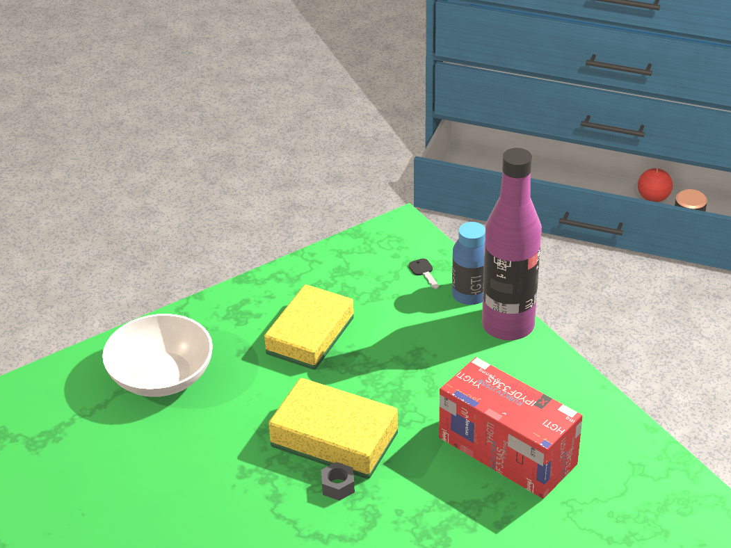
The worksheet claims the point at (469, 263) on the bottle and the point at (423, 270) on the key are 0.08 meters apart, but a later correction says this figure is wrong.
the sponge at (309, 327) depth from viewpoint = 1.63 meters
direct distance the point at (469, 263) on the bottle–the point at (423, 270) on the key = 0.1 meters
